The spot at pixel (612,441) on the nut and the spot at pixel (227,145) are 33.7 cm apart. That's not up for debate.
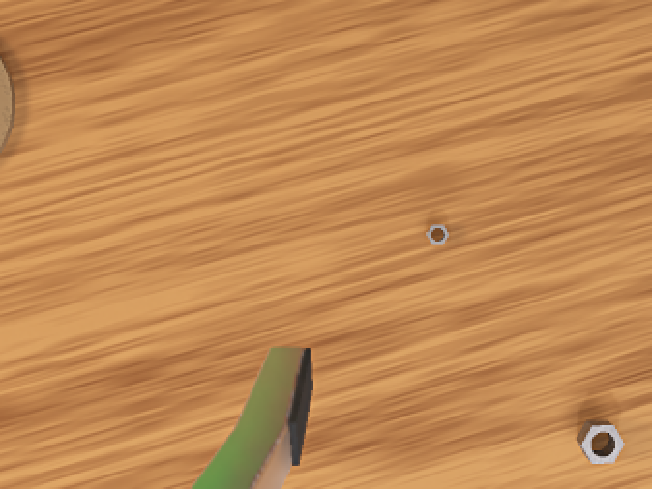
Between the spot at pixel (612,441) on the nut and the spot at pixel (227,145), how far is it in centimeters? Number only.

33.7

